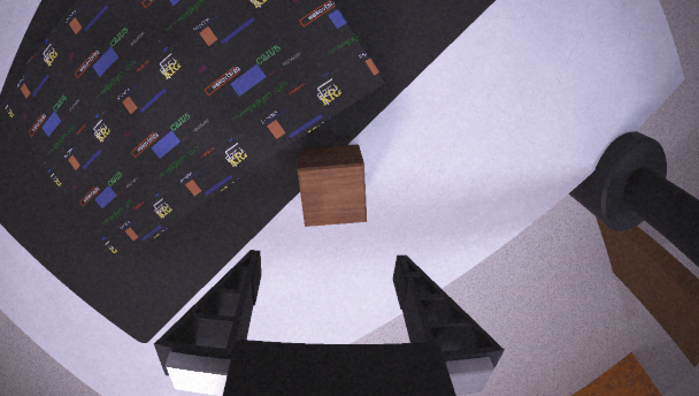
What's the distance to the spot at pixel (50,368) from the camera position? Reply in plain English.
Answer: The camera is 1689 millimetres from the spot at pixel (50,368).
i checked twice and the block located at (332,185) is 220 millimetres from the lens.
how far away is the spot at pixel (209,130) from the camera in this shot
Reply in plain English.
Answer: Depth: 217 millimetres.
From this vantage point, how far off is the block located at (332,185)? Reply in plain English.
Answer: That's 220 millimetres.
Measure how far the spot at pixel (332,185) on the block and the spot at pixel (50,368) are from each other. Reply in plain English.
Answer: It comes to 2785 millimetres.
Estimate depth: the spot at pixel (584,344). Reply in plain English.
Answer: 1799 millimetres from the camera.
